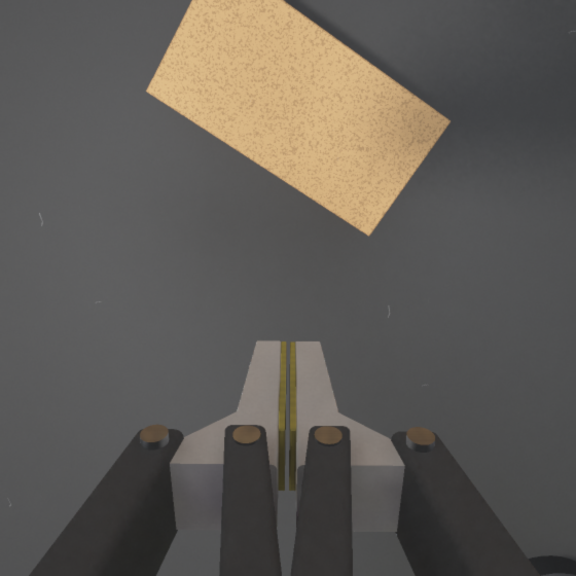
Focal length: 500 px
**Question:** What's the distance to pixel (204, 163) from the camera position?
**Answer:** about 31.4 cm

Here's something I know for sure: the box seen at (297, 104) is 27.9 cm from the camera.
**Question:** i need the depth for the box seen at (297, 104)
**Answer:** 27.9 cm

